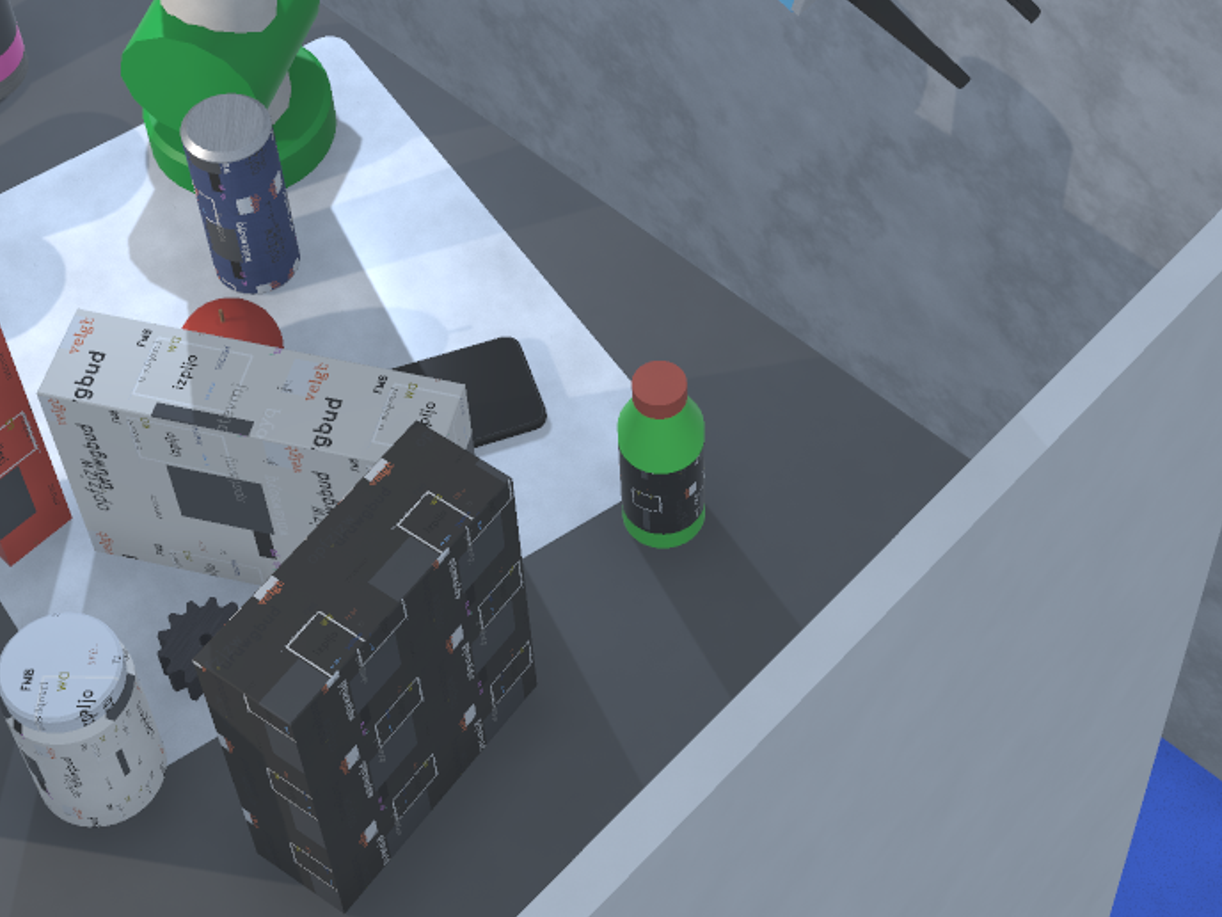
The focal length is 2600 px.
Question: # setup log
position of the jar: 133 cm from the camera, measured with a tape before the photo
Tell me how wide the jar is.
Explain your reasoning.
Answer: Depth ≈ 133.0 cm (your figure)
Edges: (20, 748), (142, 690)
Apparent size = √((142 - 20)² + (748 - 690)²) = 135 px
Actual size = depth · apparent size / focal length = 133.0 · 135 / 2600 = 6.9 cm
